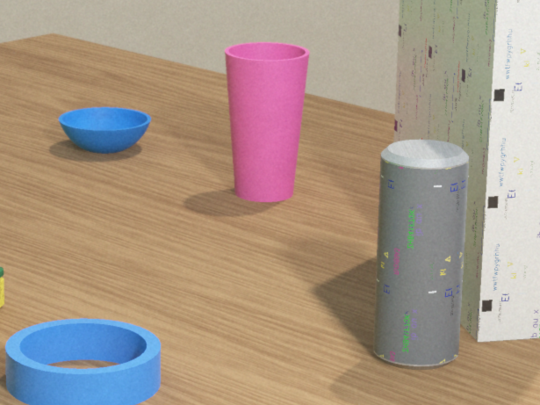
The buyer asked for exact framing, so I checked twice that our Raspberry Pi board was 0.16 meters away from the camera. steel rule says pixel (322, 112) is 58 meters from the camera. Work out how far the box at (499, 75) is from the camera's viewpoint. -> about 1.25 meters
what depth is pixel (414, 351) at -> about 1.24 meters
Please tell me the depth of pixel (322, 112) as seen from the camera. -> I think there's been a mix-up: it looks like 1.86 meters, not 58 meters.
